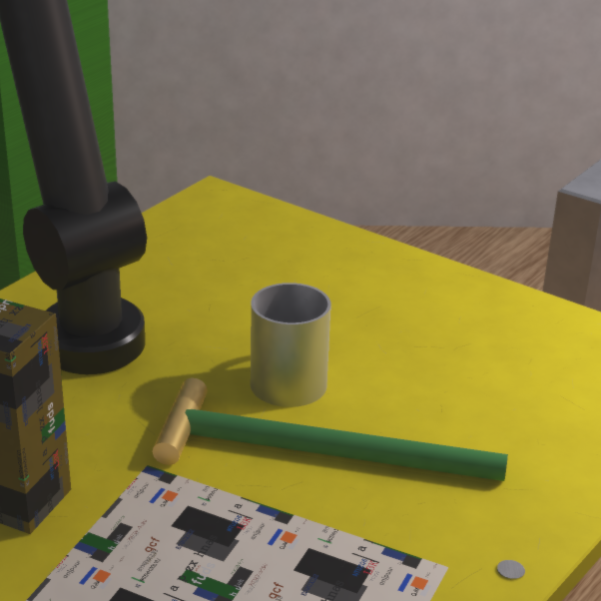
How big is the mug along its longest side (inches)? 5 in.
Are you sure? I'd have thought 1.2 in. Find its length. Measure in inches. About 5 in, I think.
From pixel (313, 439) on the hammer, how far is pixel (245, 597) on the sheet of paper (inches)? I get 8 in.
